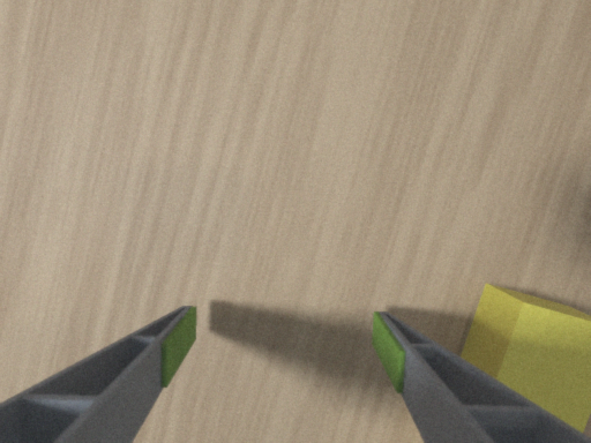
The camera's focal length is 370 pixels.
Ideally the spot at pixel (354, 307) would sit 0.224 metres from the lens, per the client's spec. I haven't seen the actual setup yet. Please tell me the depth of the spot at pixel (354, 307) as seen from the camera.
around 0.143 metres
